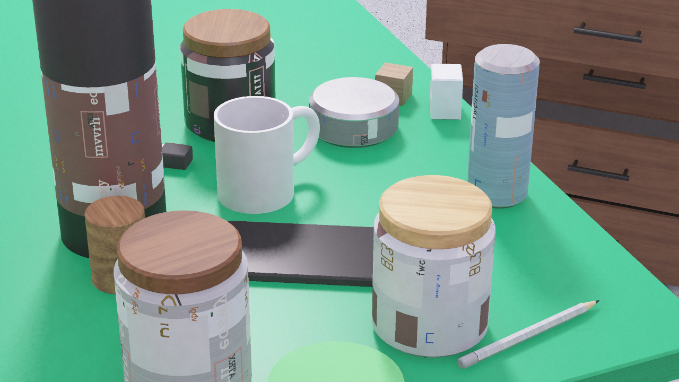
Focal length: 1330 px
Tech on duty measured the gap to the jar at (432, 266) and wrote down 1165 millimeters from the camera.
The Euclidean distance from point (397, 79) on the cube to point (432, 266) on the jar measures 518 millimeters.
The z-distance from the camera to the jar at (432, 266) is 1165 millimeters.
